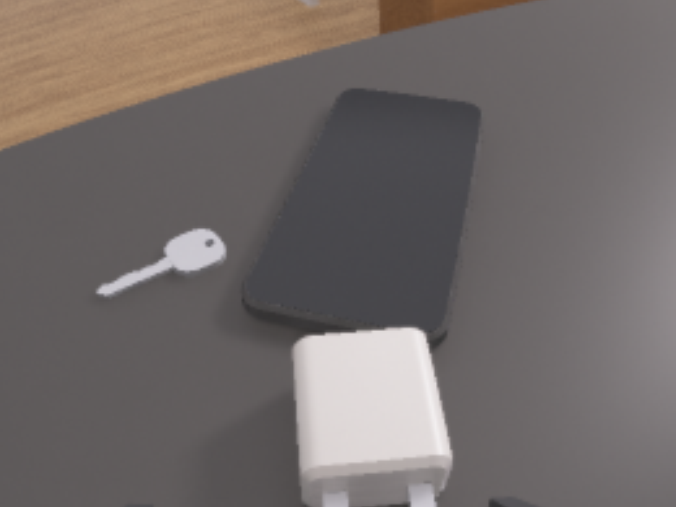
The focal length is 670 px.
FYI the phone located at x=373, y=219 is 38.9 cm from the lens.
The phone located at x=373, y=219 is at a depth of 38.9 cm.
